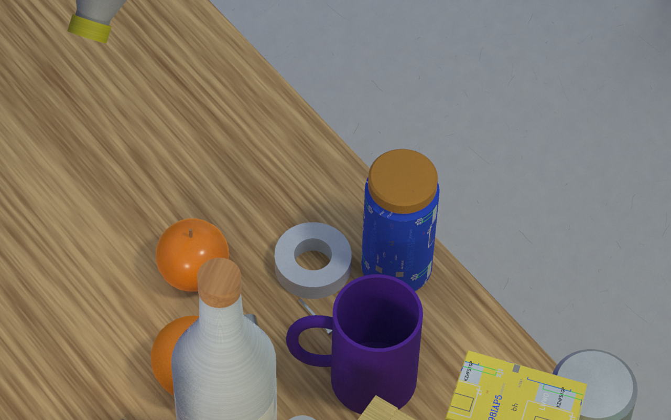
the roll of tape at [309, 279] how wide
6 cm
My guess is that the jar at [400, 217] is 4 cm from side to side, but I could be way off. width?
6 cm
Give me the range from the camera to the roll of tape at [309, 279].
181 cm
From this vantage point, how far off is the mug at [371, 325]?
177 cm
